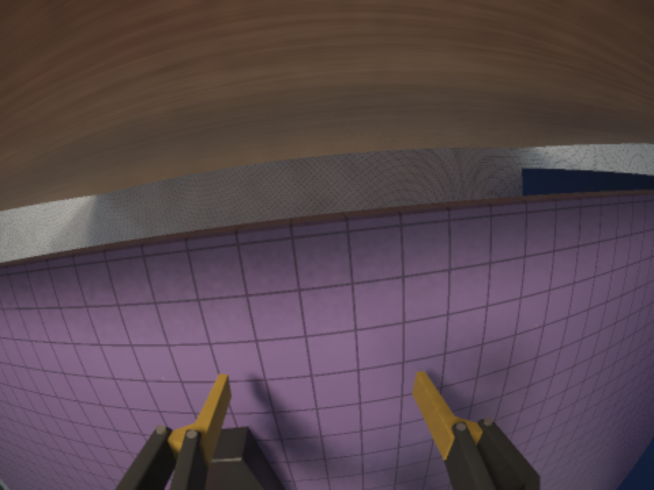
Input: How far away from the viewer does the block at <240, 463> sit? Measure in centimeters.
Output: 16.4
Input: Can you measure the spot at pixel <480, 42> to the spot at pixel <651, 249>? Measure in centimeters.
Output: 30.9
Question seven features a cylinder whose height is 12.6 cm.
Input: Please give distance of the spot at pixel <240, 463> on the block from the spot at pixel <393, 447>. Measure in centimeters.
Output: 12.4
